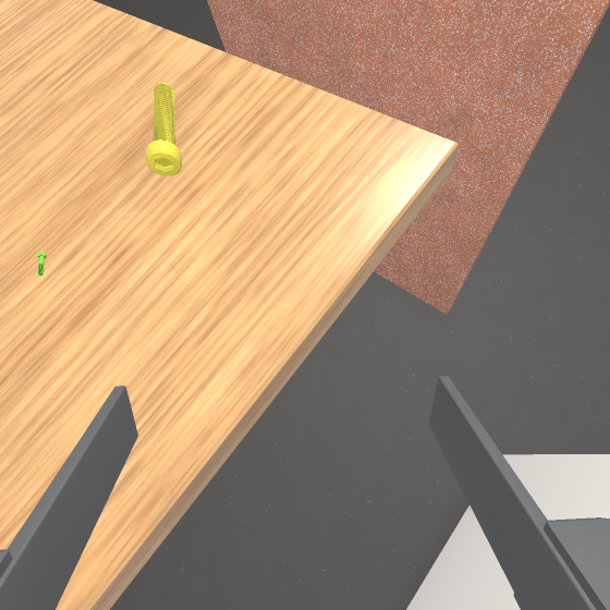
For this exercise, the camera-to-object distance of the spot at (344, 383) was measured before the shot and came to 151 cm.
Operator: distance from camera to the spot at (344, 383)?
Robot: 151 cm.
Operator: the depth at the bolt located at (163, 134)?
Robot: Roughly 37 cm.
